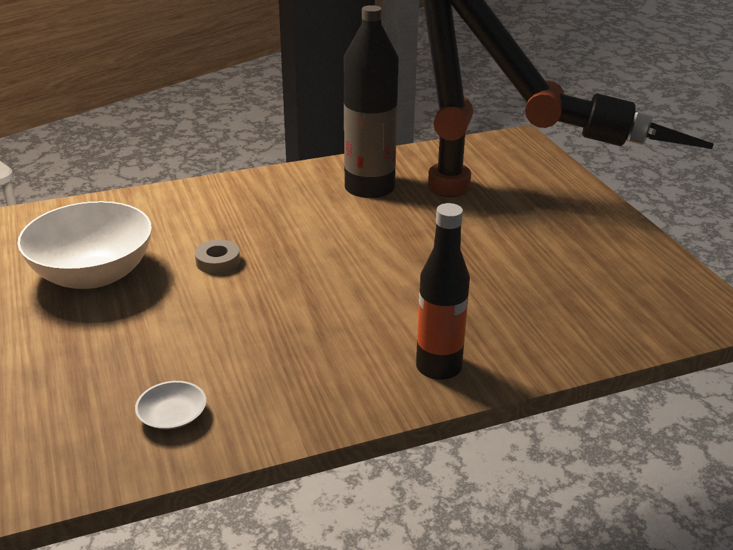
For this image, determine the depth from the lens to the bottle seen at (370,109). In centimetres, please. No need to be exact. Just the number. 144
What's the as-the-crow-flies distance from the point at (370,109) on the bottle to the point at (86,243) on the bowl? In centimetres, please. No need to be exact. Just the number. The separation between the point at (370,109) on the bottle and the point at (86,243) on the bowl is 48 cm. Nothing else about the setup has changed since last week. 48
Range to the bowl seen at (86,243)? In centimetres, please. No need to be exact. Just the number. 135
